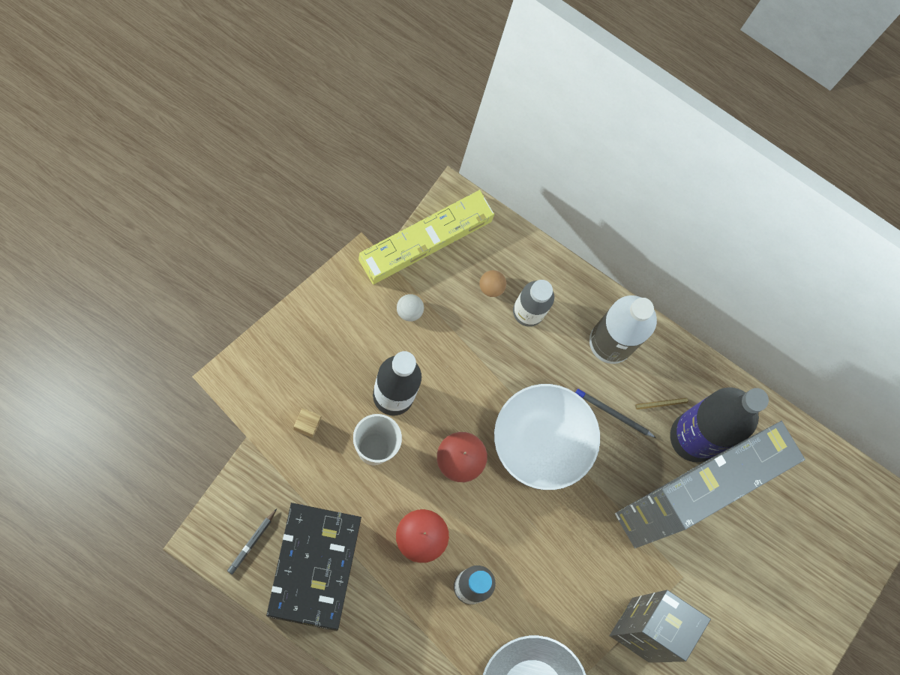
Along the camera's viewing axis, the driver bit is 7.1 ft out.
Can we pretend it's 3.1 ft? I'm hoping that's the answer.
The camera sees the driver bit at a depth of 7.1 ft.
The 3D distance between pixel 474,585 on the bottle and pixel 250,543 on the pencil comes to 1.1 ft.
